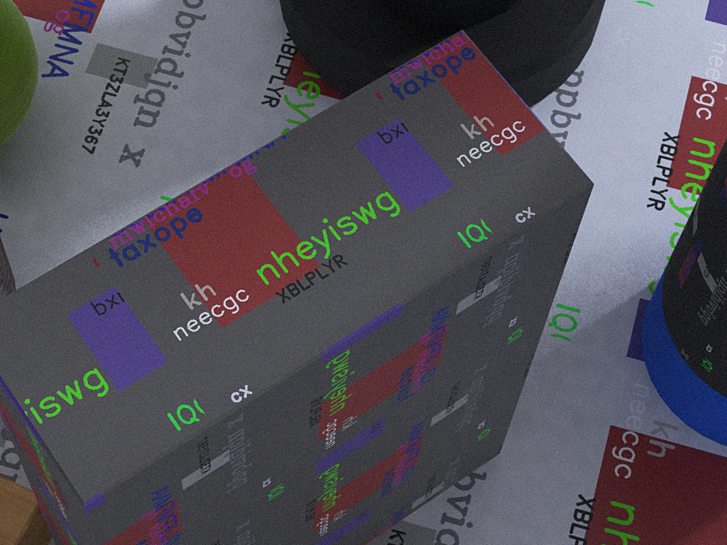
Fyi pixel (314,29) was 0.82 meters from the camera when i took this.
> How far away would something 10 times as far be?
8.2 meters
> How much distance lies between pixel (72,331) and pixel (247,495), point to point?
0.102 meters
